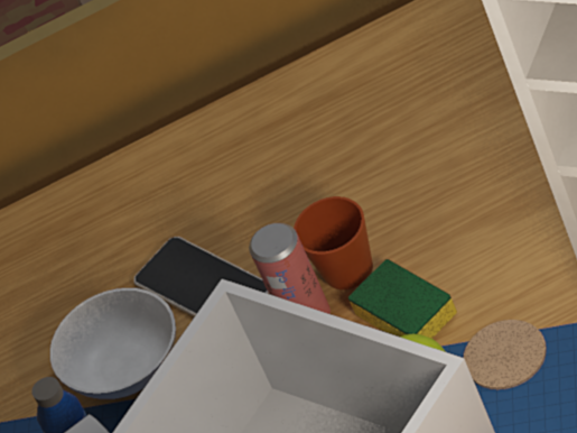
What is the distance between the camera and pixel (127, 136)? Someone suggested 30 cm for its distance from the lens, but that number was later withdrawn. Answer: approx. 434 cm
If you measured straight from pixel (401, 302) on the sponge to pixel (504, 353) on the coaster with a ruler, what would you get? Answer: approx. 13 cm
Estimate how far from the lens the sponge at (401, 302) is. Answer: approx. 400 cm
